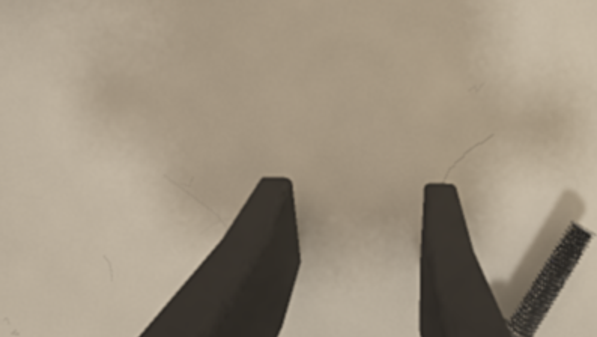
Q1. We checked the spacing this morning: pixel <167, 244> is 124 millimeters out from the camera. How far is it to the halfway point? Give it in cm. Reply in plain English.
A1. That comes to 6.2 centimetres.

